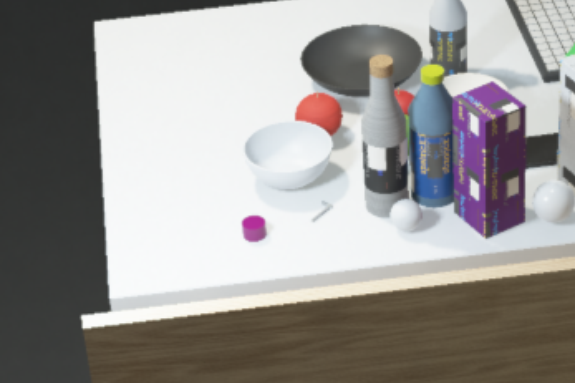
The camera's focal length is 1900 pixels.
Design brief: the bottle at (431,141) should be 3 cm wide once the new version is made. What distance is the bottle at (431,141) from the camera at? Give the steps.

Real size ~ 5.5 cm
Edges: (410, 136), (451, 135)
Size in the image = sqrt((451 - 410)**2 + (136 - 135)**2) = 41 px
Depth = focal length * real size / size in the image = 1900 * 5.5 / 41 = 254.9 cm
